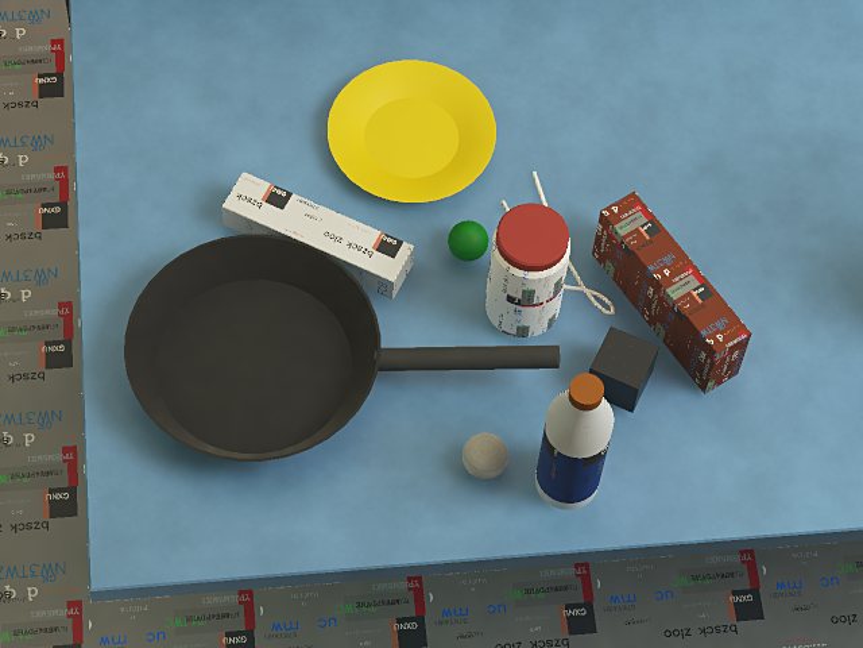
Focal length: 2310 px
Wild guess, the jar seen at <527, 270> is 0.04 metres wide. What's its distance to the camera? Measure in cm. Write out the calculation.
Physical span ≈ 7.0 cm
Edge pixels: (490, 266), (565, 275)
Span in the image = √((565 - 490)² + (275 - 266)²) = 76 px
Depth = focal length · physical span / span in the image = 2310 · 7.0 / 76 = 212.8 cm
